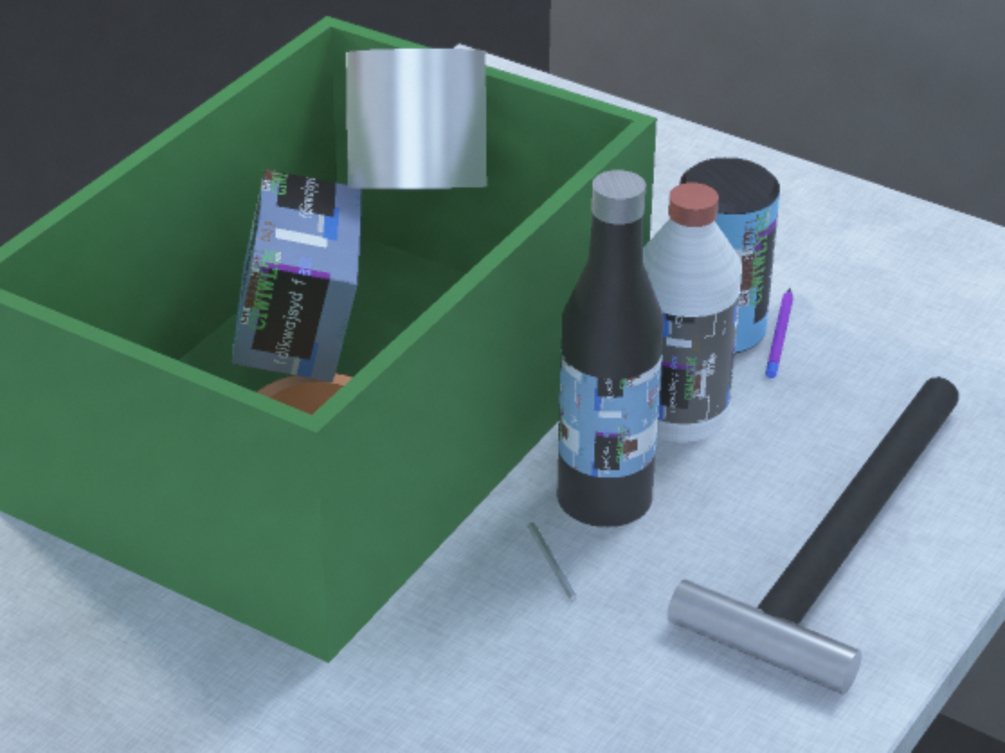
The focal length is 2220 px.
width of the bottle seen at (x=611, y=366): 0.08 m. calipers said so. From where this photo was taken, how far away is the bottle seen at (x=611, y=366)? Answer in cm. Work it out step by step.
Actual size ≈ 8.0 cm (as stated)
Edge pixels: (562, 346), (661, 351)
Apparent size = √((661 − 562)² + (351 − 346)²) = 99 px
Depth = focal length × actual size ÷ apparent size = 2220 × 8.0 ÷ 99 = 179.4 cm
